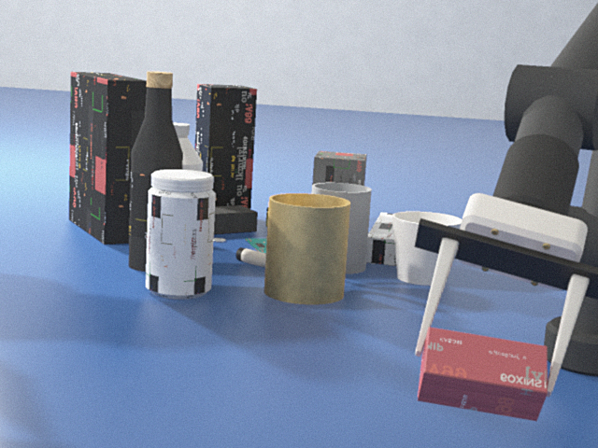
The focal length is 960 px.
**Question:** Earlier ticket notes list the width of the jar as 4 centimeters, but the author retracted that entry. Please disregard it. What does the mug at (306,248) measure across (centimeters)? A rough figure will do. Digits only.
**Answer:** 9

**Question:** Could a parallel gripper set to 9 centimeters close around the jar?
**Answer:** yes

